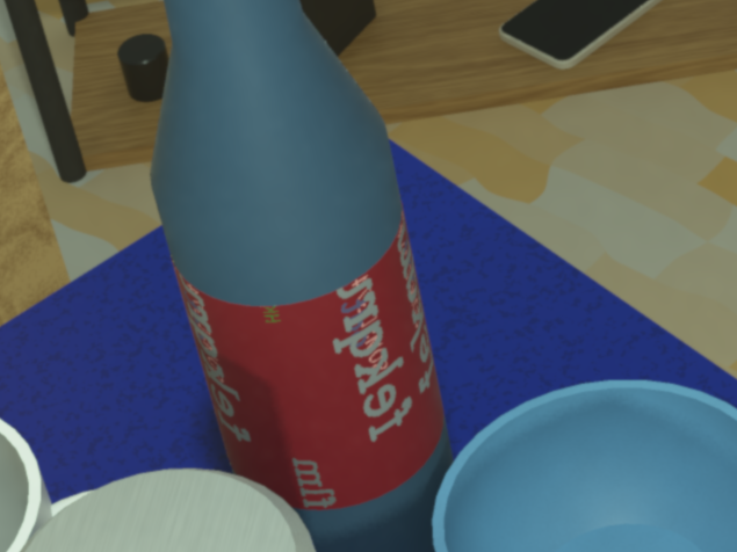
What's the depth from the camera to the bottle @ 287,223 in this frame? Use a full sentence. The camera sees the bottle @ 287,223 at a depth of 62.7 cm.
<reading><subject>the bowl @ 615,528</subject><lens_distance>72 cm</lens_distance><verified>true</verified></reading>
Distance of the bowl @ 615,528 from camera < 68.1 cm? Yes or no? No.
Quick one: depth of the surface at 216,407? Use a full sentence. The surface at 216,407 has a depth from the camera of 69.1 cm.
